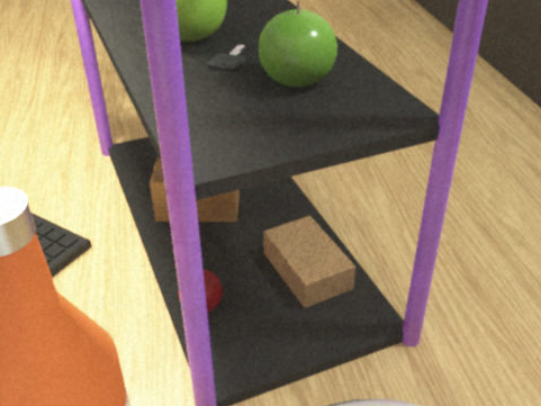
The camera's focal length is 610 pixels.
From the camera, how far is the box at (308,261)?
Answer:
The camera is 0.621 m from the box at (308,261).
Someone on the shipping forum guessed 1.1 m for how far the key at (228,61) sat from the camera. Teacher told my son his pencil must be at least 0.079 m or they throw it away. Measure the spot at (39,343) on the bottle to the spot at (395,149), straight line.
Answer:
approx 0.269 m
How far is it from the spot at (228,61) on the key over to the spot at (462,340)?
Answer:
My estimate is 0.347 m.
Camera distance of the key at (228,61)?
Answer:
Around 0.532 m.
